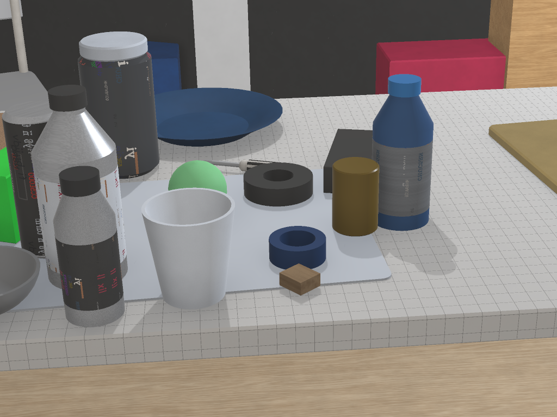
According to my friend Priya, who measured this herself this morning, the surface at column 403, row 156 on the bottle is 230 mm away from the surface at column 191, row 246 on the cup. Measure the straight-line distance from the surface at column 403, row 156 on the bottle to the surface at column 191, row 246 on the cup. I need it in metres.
0.23 m
